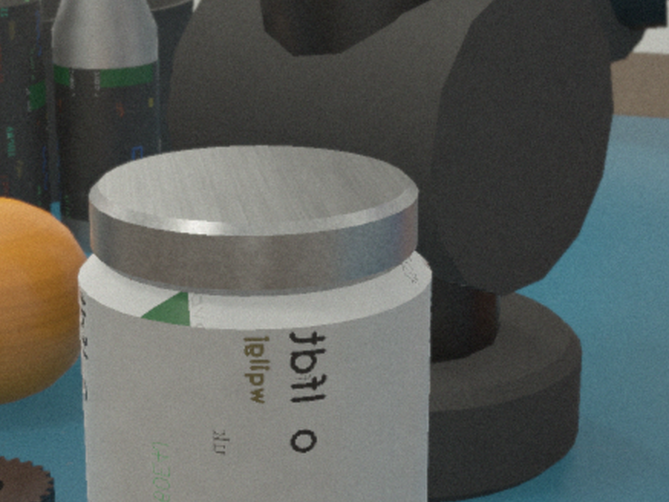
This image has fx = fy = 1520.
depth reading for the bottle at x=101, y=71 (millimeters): 666
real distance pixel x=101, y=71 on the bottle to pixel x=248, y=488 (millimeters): 393
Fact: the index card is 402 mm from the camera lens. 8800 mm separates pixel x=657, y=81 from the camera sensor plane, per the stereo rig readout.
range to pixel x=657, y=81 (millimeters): 8800
